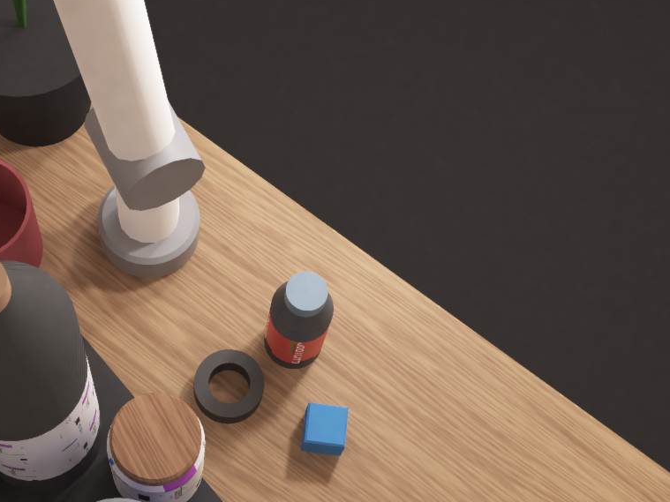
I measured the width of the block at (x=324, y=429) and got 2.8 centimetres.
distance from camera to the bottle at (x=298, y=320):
74.1 centimetres.
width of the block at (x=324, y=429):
2.8 centimetres.
